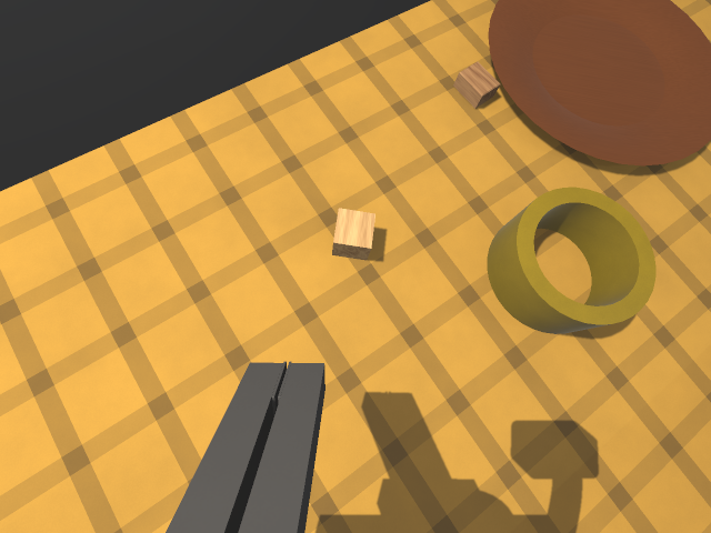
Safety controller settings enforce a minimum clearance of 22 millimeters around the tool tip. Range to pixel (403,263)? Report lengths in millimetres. 298 millimeters
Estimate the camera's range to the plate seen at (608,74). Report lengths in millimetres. 372 millimeters
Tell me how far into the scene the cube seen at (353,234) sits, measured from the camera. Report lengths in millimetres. 271 millimeters
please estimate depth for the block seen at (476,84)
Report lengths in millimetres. 335 millimeters
